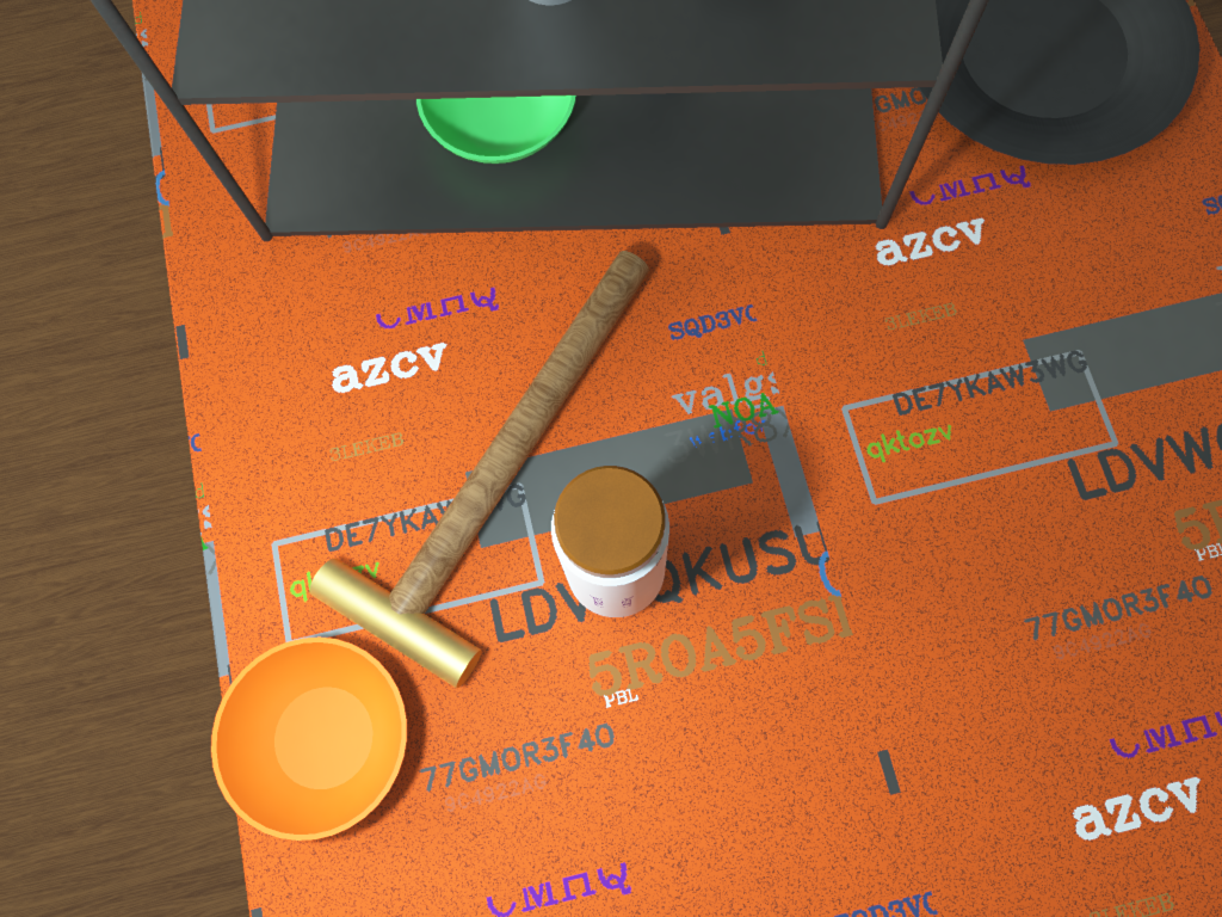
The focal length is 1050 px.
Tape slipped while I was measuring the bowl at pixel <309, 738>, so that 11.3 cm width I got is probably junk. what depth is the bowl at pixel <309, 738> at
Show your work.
Real span ~ 11.3 cm
Endpoints: (213, 739), (406, 739)
Span in pixels = 406 - 213 = 193 px
Distance from the camera = focal length * real span / span in pixels = 1050 * 11.3 / 193 = 61.5 cm
